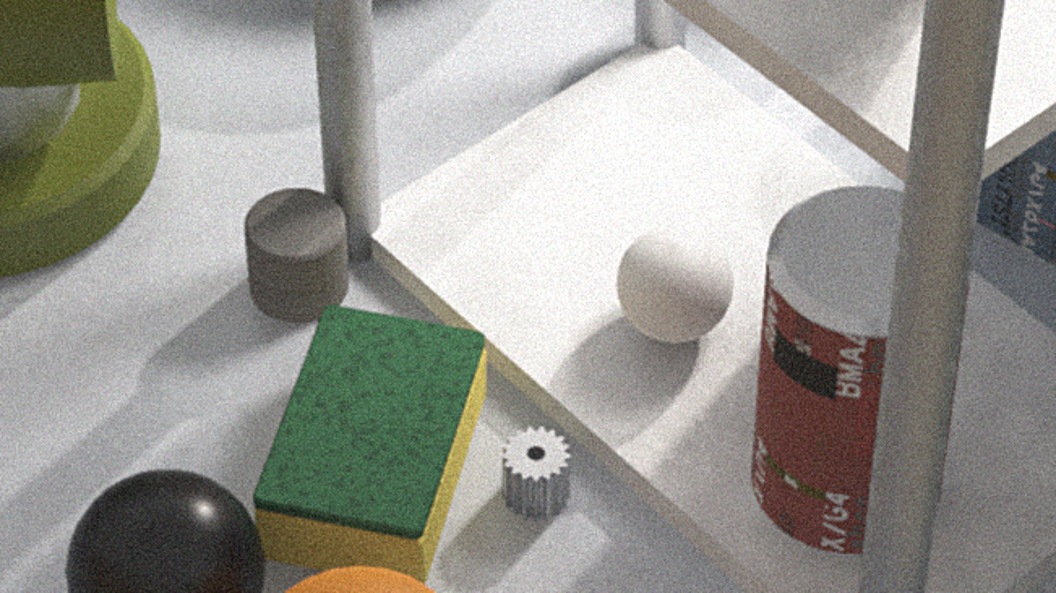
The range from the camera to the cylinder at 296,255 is 1174 mm.
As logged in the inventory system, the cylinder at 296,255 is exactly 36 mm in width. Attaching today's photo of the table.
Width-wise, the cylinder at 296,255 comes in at 36 mm.
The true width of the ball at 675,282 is 41 mm.
